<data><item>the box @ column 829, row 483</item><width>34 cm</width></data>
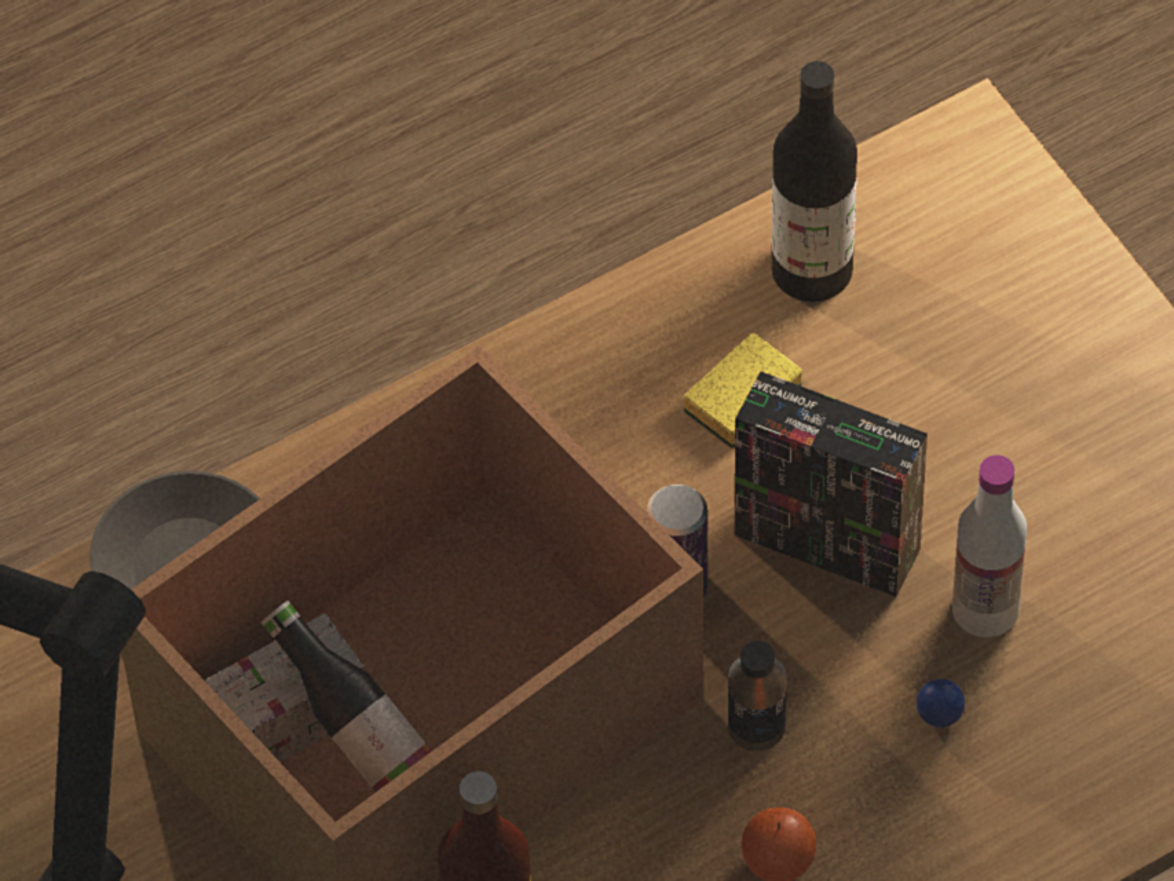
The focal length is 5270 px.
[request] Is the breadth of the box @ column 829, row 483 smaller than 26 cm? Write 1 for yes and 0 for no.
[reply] 0
